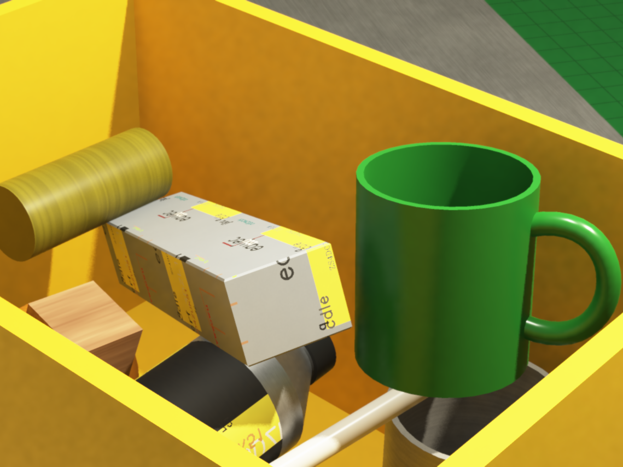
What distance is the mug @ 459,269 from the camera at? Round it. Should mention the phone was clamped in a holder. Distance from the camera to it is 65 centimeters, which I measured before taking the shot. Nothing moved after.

65 centimeters.

